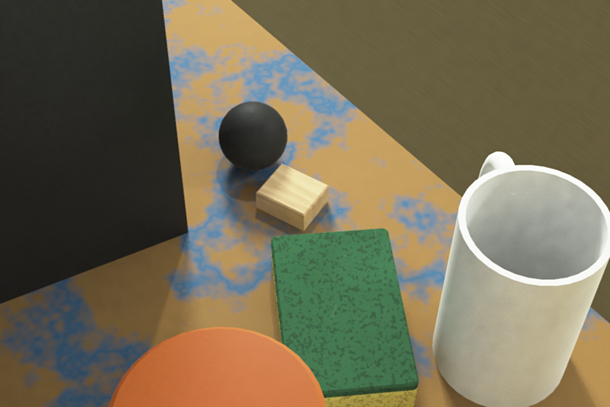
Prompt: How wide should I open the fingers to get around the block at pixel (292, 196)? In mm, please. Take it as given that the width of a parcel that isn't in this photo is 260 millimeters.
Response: 35 millimeters

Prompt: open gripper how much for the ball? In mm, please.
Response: 39 millimeters

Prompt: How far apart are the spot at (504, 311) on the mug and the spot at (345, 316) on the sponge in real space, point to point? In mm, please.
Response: 92 millimeters

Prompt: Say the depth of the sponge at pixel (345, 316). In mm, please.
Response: 508 millimeters

